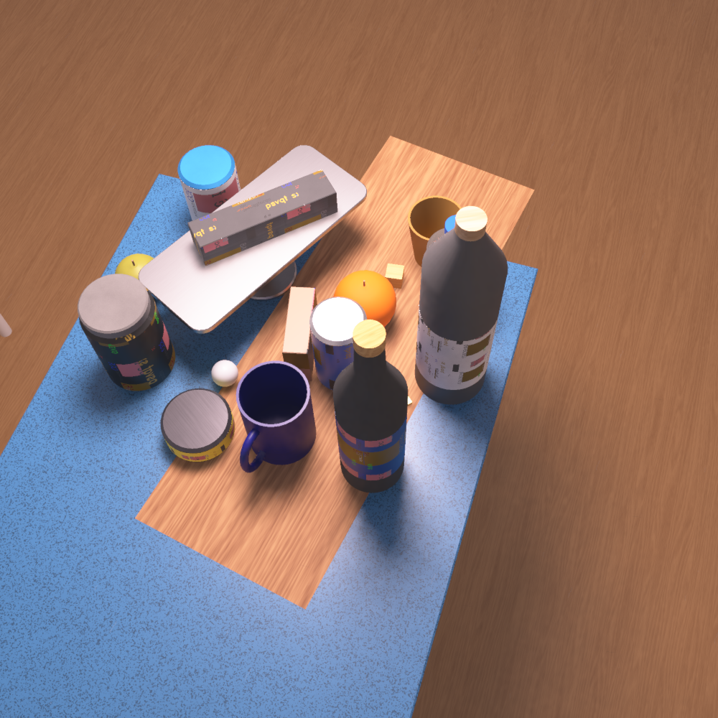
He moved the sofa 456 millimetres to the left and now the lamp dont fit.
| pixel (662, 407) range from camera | 2006 millimetres. |
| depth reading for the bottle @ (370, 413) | 870 millimetres. |
